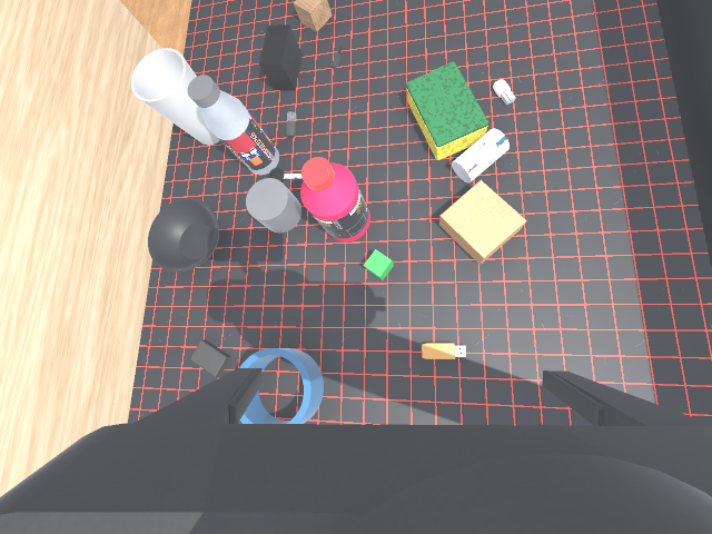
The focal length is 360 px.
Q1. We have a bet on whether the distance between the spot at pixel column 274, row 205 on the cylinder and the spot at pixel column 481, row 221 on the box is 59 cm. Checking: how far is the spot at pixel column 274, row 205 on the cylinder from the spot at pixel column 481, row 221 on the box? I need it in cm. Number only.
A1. 24.4

